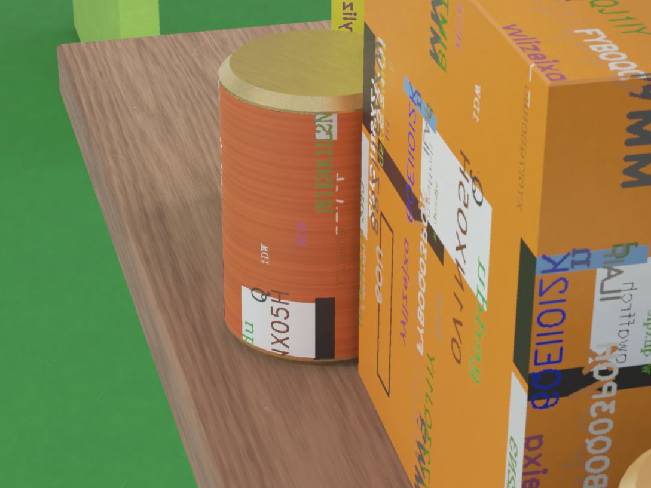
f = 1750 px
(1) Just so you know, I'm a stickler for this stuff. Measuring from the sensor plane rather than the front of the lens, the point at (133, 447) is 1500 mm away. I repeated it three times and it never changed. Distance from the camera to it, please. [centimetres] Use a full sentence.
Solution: The distance from the camera to the point at (133, 447) is 150 cm.
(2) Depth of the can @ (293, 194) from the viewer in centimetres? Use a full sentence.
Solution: The distance between the lens and the can @ (293, 194) is 46.9 cm.
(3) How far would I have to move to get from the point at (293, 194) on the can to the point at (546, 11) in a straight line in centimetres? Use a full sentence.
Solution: The 3D distance between the point at (293, 194) on the can and the point at (546, 11) comes to 13.7 cm.
